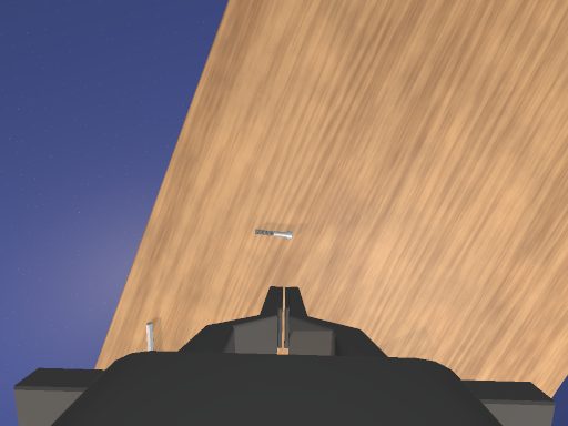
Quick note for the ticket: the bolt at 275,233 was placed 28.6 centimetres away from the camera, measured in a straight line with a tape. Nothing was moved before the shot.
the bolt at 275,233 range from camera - 28.6 centimetres
